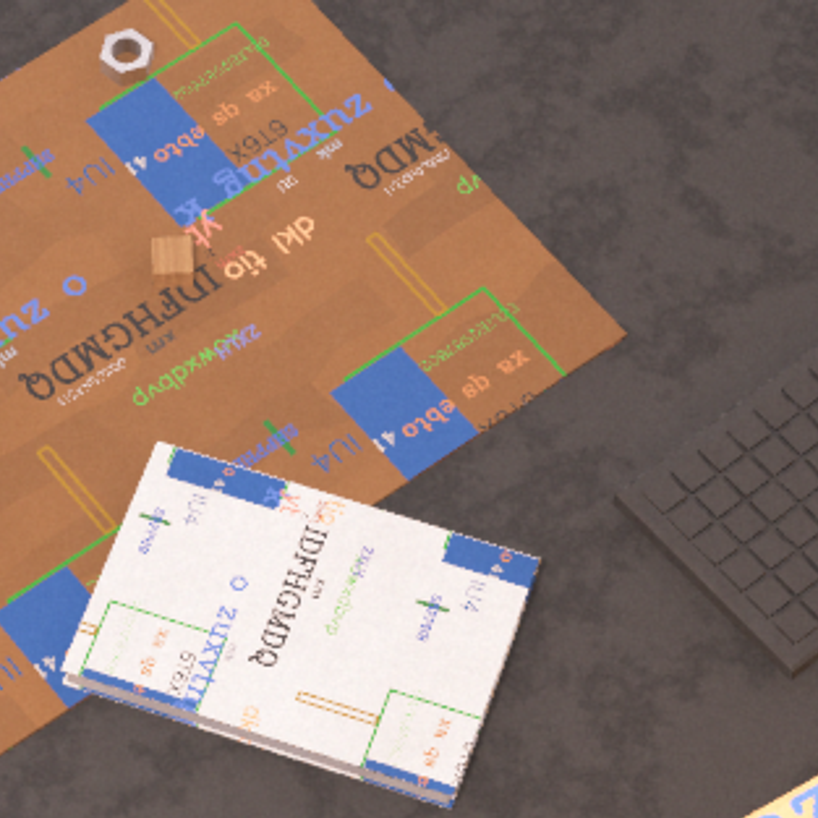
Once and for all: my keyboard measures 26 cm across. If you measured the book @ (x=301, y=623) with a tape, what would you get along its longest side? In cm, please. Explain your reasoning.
Depth ~ 188.4 cm
Edge pixels: (108, 559), (496, 684)
Size in the image = sqrt((496 - 108)**2 + (684 - 559)**2) = 408 px
Focal length ~ 3800 px
Physical size = depth * size in the image / focal length = 188.4 * 408 / 3800 = 20.2 cm
